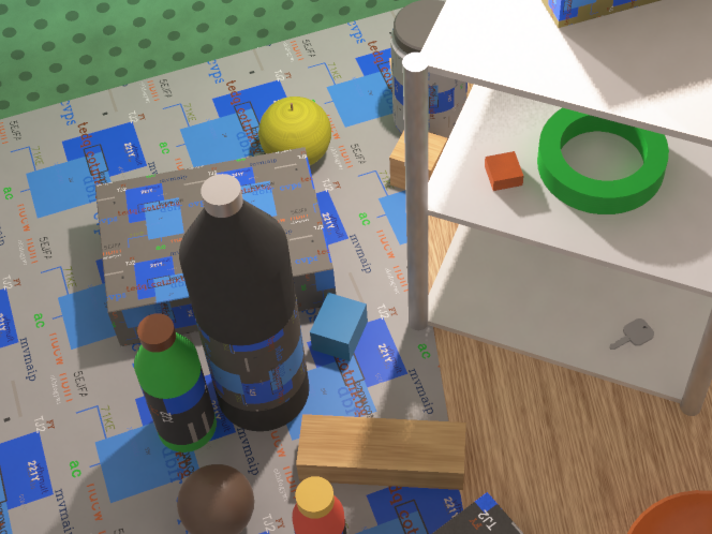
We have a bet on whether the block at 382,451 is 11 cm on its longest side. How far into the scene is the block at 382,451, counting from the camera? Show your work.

Real size ≈ 14.7 cm
Opposite edges: (298, 447), (463, 456)
Size in pixels = √((463 − 298)² + (456 − 447)²) = 165 px
Focal length ≈ 1270 px
Depth = focal length × real size / size in pixels = 1270 × 14.7 / 165 = 113.1 cm
